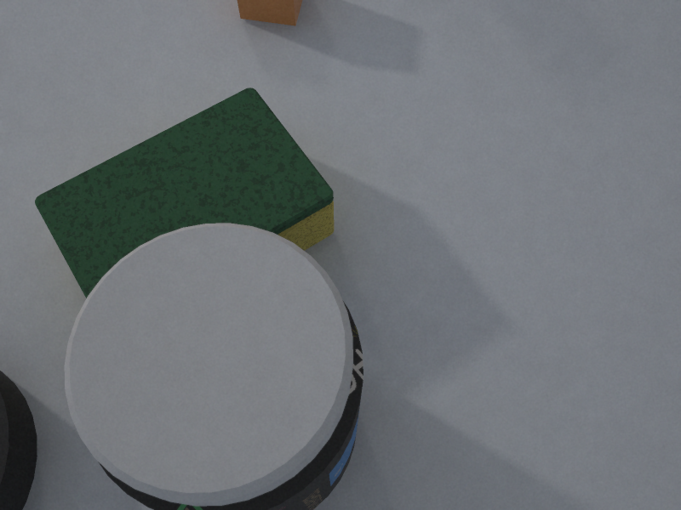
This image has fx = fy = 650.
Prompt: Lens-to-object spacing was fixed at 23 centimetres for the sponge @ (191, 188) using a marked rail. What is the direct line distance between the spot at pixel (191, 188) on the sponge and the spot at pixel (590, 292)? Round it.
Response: Straight line: 15 centimetres.

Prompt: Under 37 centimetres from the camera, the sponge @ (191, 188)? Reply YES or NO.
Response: YES

